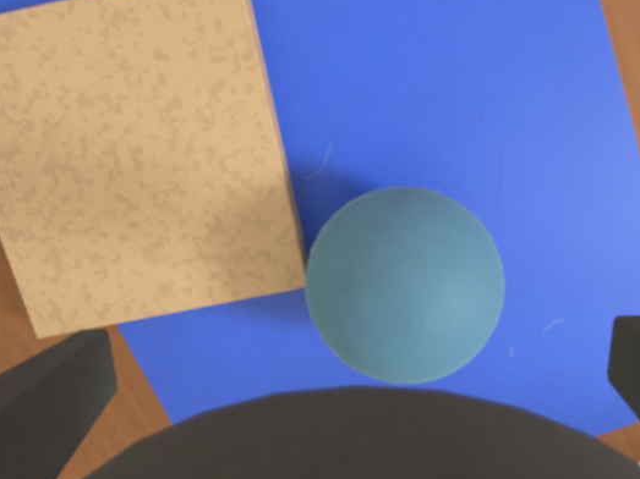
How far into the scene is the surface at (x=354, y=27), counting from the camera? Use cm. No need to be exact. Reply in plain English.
The distance from the camera to the surface at (x=354, y=27) is 19 cm.
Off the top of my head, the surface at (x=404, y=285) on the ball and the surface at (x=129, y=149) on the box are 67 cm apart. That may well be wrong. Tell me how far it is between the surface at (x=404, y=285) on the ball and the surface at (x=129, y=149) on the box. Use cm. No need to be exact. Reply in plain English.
Measured in 3D, the distance from the surface at (x=404, y=285) on the ball to the surface at (x=129, y=149) on the box is 11 cm.
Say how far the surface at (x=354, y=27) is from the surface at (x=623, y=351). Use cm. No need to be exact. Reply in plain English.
A straight line from the surface at (x=354, y=27) to the surface at (x=623, y=351) would be 15 cm long.
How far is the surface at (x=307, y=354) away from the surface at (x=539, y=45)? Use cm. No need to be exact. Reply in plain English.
Going straight from the surface at (x=307, y=354) to the surface at (x=539, y=45) covers 16 cm.
